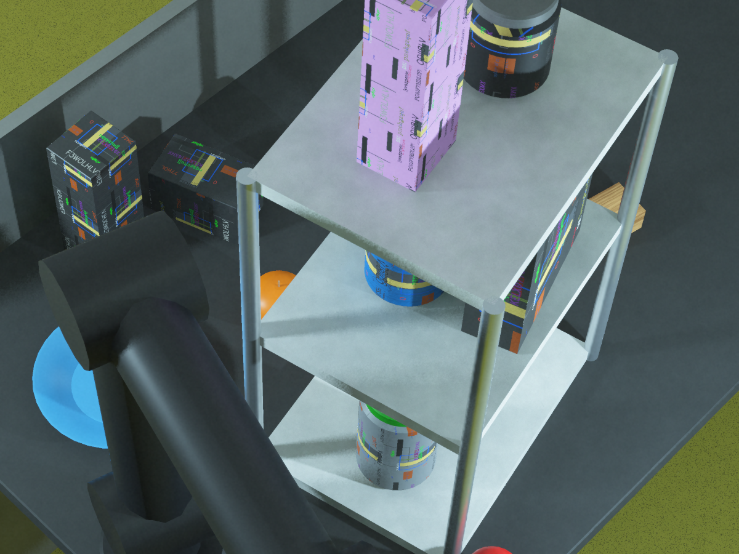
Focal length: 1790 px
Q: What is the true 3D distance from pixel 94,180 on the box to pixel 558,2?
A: Going straight from pixel 94,180 on the box to pixel 558,2 covers 0.64 m.
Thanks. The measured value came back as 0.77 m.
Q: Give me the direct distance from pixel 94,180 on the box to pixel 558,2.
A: The segment joining pixel 94,180 on the box and pixel 558,2 has a length of 0.77 m.
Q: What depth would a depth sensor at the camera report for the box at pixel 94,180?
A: The z-distance from the camera to the box at pixel 94,180 is 2.41 m.
